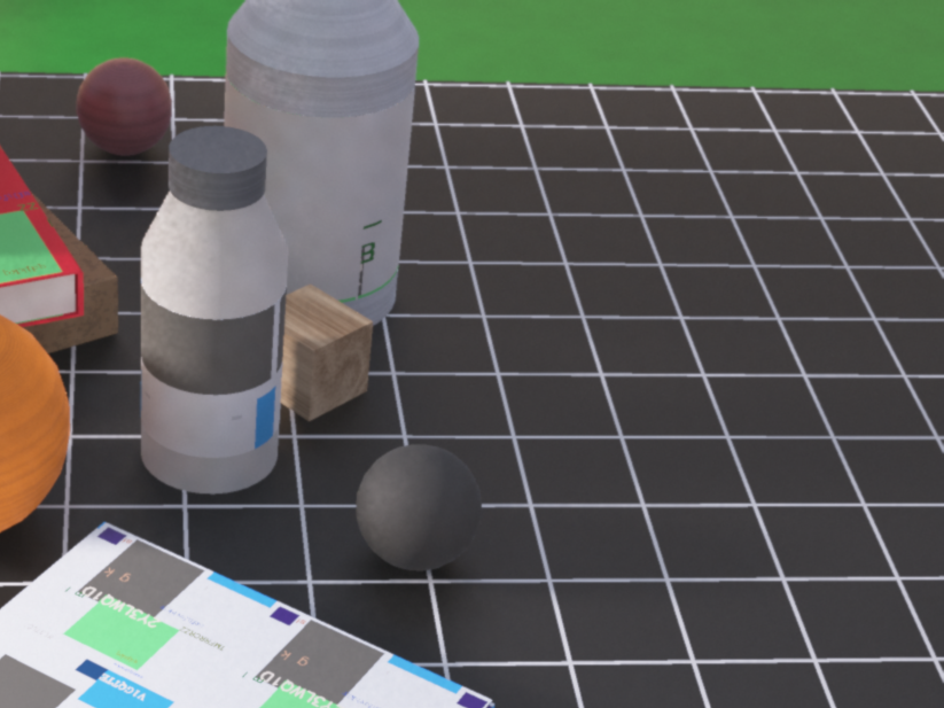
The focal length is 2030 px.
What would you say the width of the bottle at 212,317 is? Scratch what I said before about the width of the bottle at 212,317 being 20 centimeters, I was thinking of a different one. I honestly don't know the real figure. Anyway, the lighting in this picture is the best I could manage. 4.5 centimeters
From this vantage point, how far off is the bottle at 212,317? 62.9 centimeters
